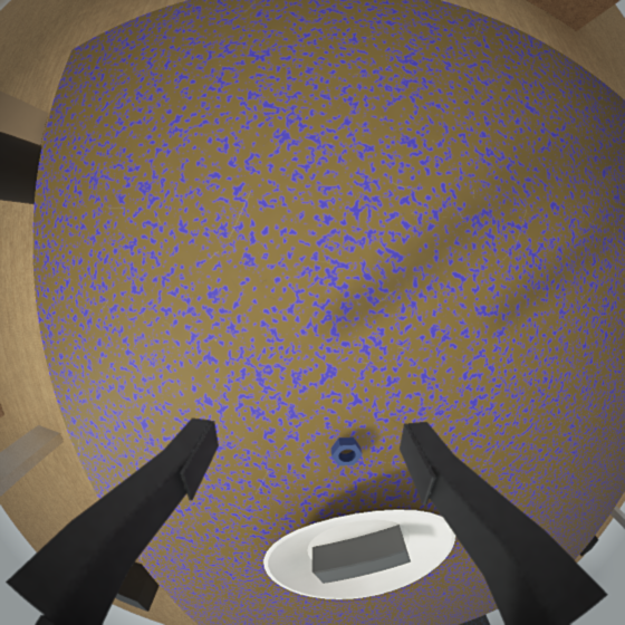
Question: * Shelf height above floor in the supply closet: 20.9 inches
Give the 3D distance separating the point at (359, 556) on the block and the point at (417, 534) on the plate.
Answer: About 2.1 inches.

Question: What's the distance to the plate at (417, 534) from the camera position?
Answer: Somewhere near 6.7 inches.

